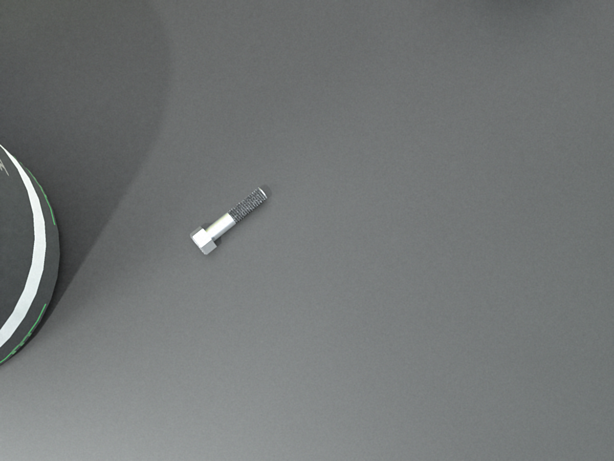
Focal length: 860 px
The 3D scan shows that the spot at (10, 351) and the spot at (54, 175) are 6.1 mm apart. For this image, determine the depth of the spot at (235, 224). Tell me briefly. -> Maybe 28.6 cm.
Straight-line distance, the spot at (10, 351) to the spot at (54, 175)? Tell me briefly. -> It looks closer to 6.1 cm, so I'd double-check that 6.1 mm.
